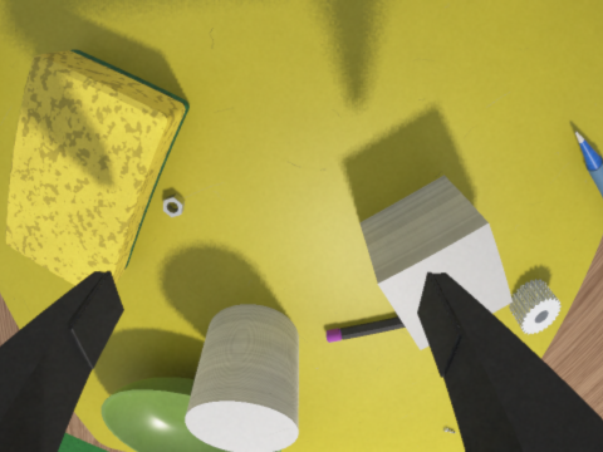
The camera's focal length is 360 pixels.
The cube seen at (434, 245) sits 131 millimetres from the camera.
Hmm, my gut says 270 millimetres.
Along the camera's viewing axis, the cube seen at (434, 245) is 131 millimetres out.
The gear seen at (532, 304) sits 186 millimetres from the camera.
